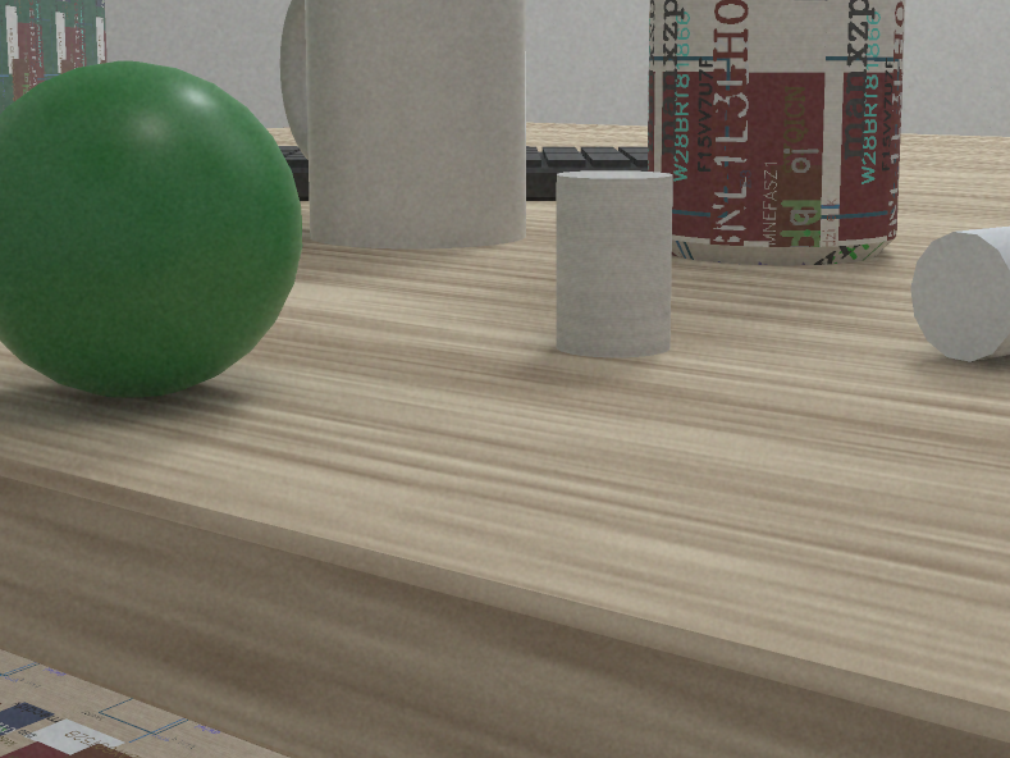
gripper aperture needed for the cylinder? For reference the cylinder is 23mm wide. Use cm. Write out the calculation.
Actual size ≈ 2.3 cm (from the question)
Answer: 2.3 cm
